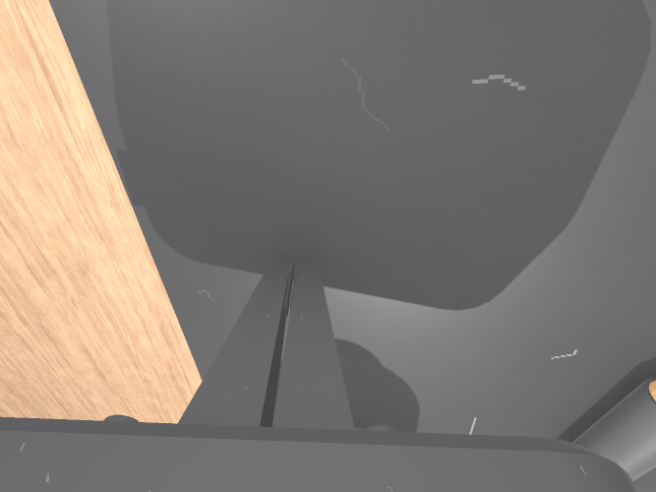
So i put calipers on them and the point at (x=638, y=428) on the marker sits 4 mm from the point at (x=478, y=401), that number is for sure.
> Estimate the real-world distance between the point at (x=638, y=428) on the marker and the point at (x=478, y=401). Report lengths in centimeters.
That 4 mm doesn't fit this picture. I'd estimate 4 centimetres.
